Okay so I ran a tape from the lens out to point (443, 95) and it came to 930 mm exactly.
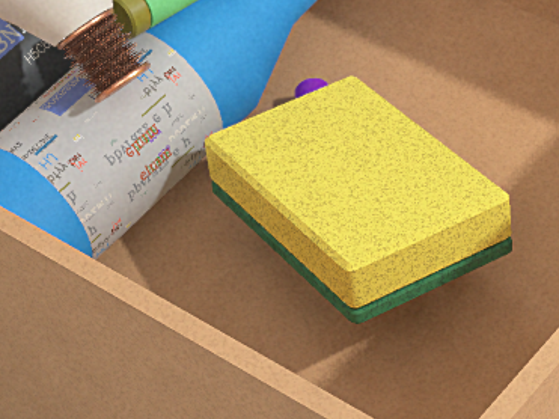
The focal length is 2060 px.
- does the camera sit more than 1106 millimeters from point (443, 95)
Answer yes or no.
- No.
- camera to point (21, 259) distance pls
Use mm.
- 657 millimeters from the camera.
